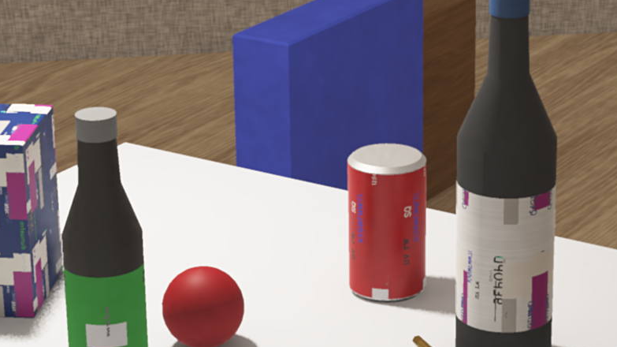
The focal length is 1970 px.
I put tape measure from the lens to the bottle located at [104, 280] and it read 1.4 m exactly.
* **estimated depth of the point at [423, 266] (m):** 1.63
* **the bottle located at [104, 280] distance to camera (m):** 1.4
